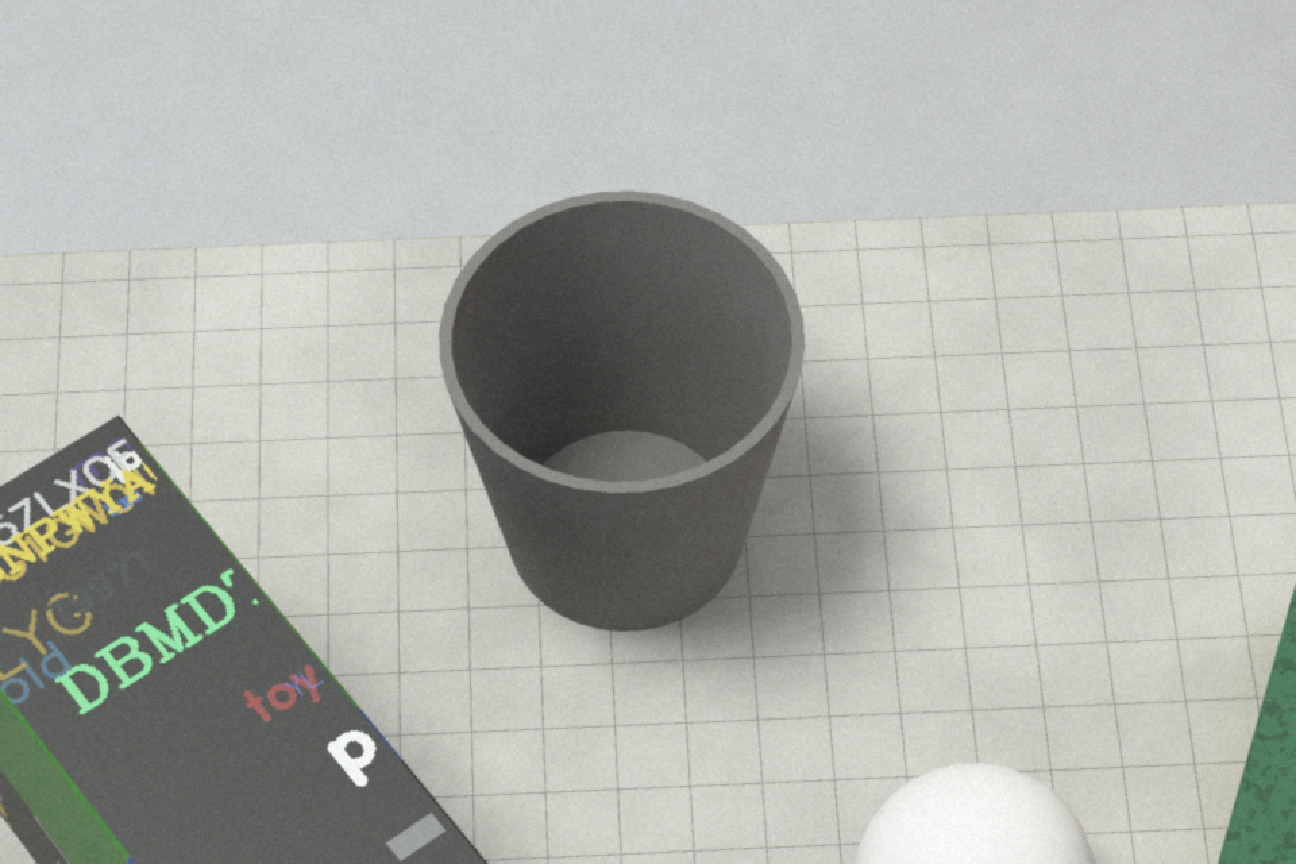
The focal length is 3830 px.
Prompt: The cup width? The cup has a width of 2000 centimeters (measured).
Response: It looks closer to 8.3 centimeters, so I'd double-check that 2000 centimeters.

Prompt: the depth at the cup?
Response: About 97.9 centimeters.

